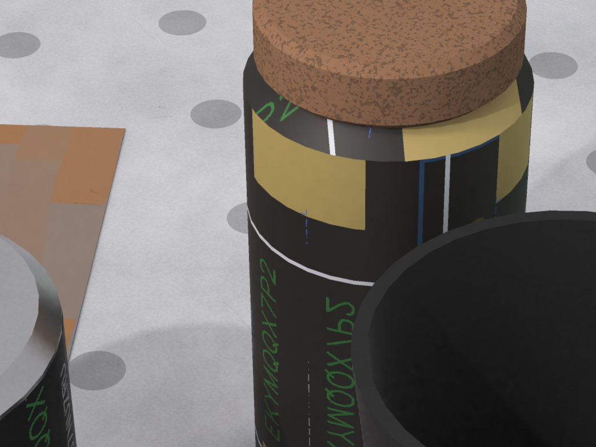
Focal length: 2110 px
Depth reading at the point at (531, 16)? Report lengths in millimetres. 689 millimetres
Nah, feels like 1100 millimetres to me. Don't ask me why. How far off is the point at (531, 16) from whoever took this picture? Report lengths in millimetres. 689 millimetres
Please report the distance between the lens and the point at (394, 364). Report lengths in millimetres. 407 millimetres
